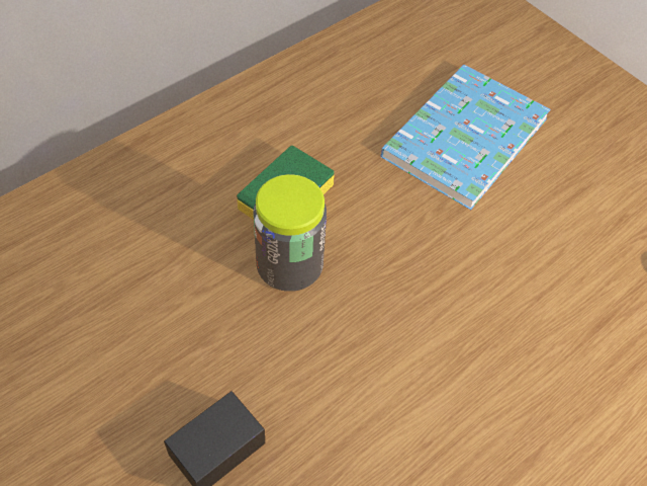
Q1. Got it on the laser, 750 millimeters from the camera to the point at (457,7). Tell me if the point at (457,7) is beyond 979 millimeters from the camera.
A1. no

